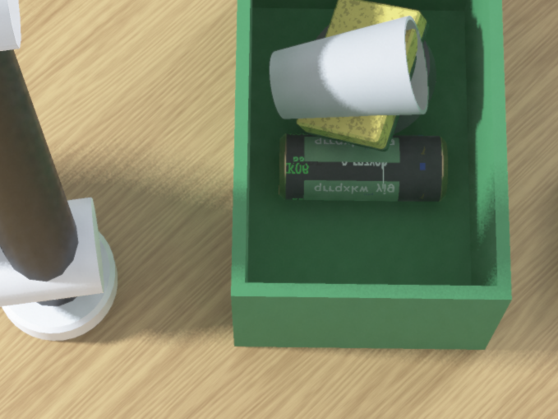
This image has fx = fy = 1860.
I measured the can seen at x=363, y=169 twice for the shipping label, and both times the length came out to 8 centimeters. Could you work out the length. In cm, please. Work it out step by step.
True size: about 8.0 cm (from the question)
There's nothing to calculate: the length is 8.0 cm.
